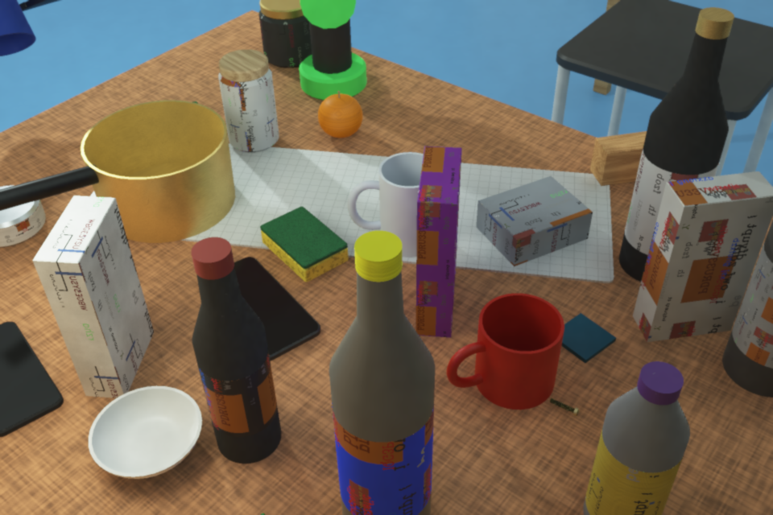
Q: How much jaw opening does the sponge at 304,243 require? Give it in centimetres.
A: About 6.6 centimetres.
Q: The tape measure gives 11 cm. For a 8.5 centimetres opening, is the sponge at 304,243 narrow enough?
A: no
